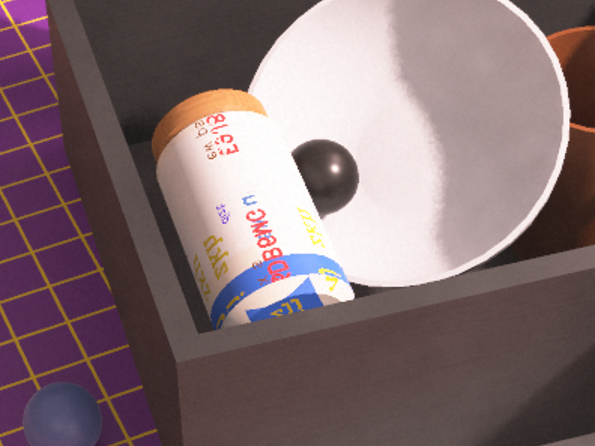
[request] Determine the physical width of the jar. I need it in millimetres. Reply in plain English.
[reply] The true width of the jar is 64mm.
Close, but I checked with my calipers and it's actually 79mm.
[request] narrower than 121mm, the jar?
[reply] Yep.
